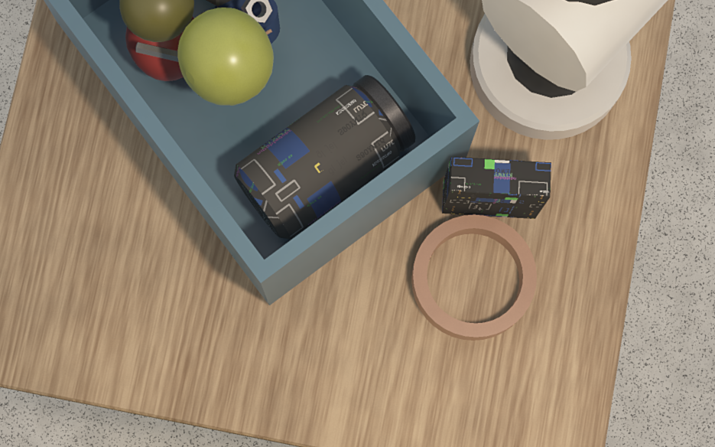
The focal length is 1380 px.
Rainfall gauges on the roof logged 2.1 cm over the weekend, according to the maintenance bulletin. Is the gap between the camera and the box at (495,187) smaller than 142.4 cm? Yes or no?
Yes

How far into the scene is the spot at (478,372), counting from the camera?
Roughly 109.8 cm

